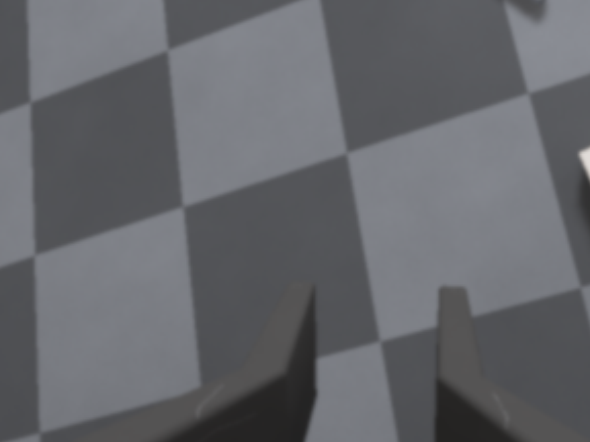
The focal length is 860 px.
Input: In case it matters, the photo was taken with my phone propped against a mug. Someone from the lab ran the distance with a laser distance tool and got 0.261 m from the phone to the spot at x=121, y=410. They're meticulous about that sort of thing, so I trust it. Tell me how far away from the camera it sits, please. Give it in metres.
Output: 0.261
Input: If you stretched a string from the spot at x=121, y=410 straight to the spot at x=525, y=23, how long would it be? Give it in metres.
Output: 0.158
